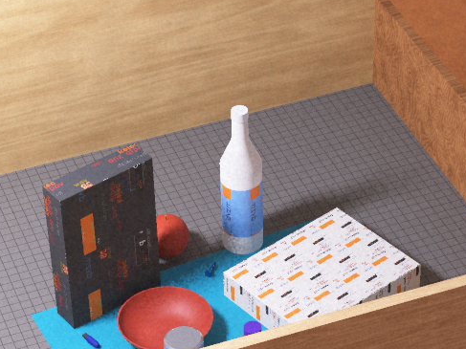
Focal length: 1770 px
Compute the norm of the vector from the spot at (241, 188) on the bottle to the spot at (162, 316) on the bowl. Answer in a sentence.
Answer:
The straight-line distance between the spot at (241, 188) on the bottle and the spot at (162, 316) on the bowl is 0.27 m.
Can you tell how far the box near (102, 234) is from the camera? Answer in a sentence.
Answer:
The z-distance from the camera to the box near (102, 234) is 3.07 m.
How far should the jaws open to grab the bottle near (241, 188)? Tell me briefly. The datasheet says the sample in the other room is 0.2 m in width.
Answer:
Edge to edge, the bottle near (241, 188) spans 0.07 m.
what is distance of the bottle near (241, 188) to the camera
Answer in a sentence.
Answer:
Seen from the camera, the bottle near (241, 188) lies at a depth of 3.19 m.
